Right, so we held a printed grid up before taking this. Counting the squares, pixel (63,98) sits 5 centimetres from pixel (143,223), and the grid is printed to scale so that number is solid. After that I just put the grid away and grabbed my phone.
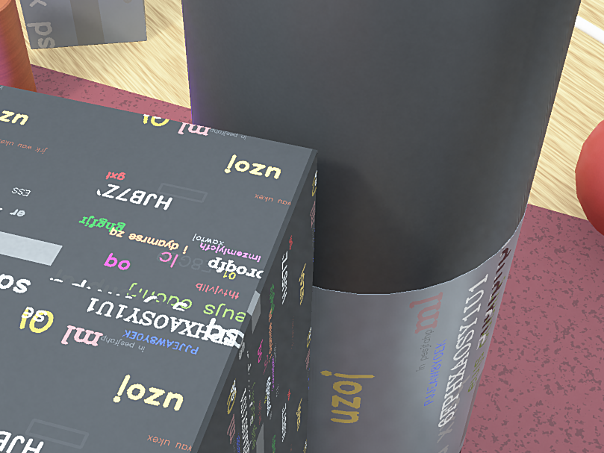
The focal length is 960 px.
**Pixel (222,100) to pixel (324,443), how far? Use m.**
Around 0.154 metres

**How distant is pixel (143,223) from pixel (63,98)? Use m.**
0.05 metres

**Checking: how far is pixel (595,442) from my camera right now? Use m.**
Around 0.489 metres

